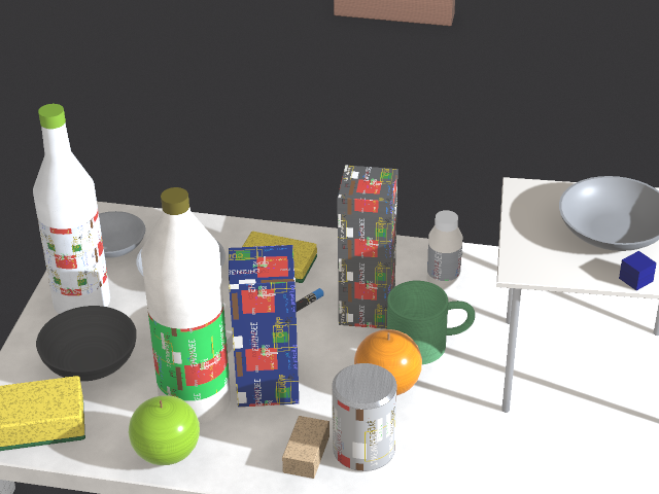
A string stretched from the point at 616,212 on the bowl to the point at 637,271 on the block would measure 0.14 metres.
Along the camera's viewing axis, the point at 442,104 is 3.49 metres out.
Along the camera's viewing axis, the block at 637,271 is 1.5 metres out.
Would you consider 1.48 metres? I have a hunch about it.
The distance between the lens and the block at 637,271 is 1.5 metres.
